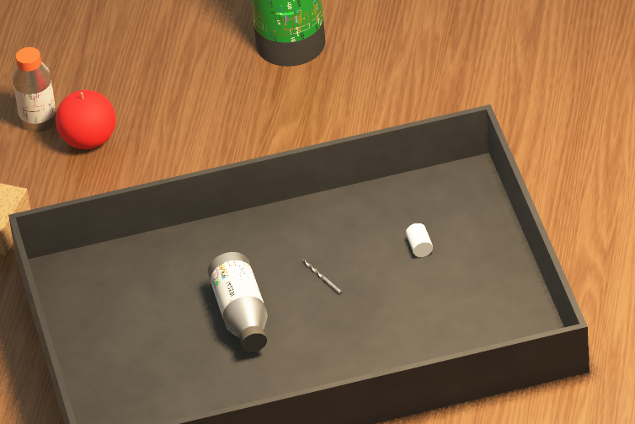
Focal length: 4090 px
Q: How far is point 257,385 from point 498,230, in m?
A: around 0.37 m
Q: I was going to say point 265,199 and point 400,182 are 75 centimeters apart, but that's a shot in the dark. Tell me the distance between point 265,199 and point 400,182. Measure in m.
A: around 0.17 m
